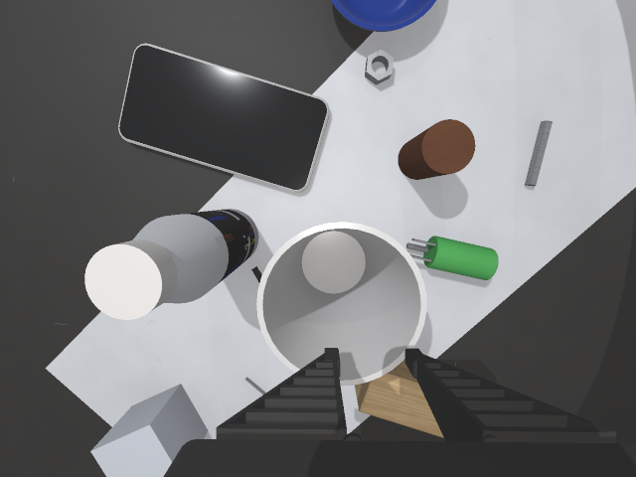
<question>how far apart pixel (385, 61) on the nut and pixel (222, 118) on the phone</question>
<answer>around 13.2 cm</answer>
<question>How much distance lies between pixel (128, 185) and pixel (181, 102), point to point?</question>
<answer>around 8.1 cm</answer>
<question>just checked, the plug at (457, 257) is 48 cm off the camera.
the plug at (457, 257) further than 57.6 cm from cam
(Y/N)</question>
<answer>N</answer>
